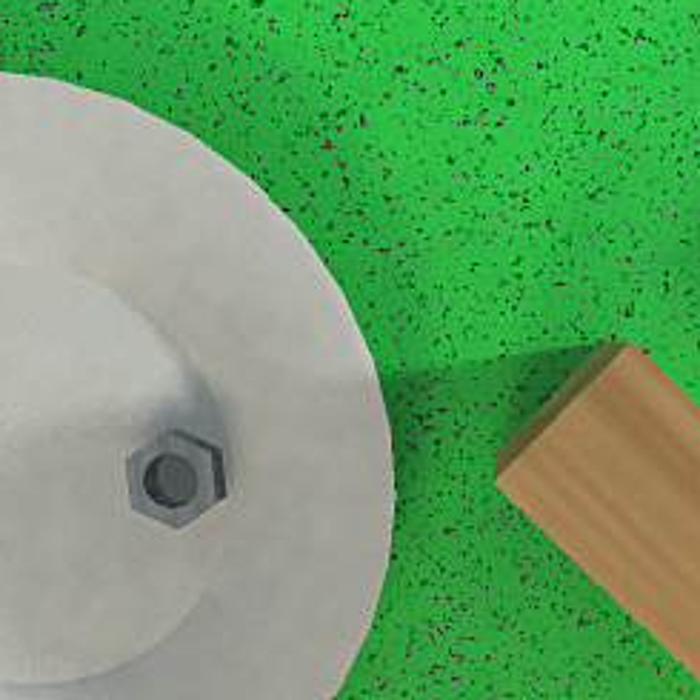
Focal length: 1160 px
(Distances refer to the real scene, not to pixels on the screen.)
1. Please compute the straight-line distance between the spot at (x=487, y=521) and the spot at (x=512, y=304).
Around 4.3 cm
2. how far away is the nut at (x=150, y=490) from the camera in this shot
Around 22.5 cm
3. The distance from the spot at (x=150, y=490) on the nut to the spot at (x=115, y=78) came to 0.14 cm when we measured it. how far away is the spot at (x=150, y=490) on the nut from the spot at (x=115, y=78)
About 7.7 cm, going by the photo. Is 0.14 cm a typo?
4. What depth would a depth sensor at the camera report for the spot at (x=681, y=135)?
Around 22.2 cm
